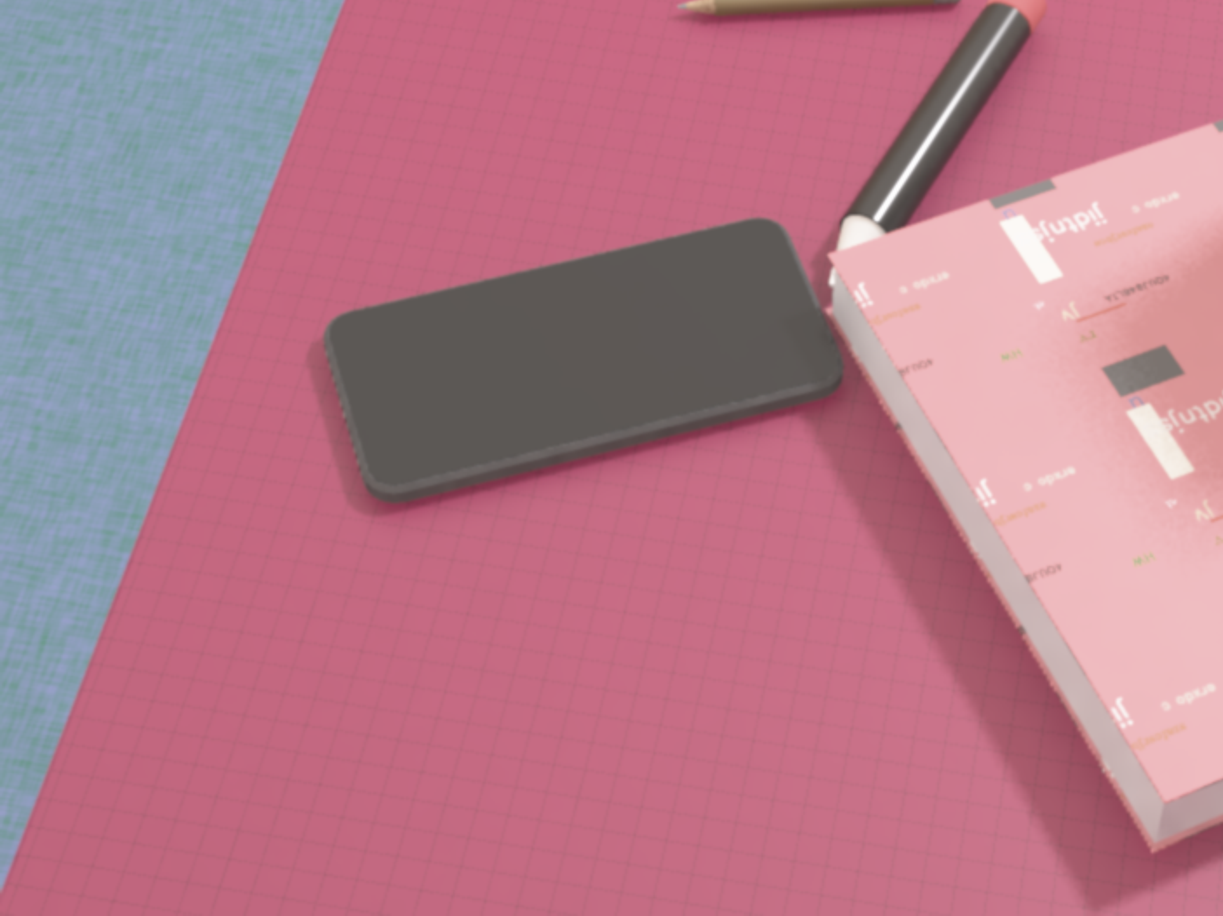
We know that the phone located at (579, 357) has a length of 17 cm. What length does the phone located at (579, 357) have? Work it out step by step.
Real size ≈ 17.0 cm (your figure)
So the length is 17.0 cm.
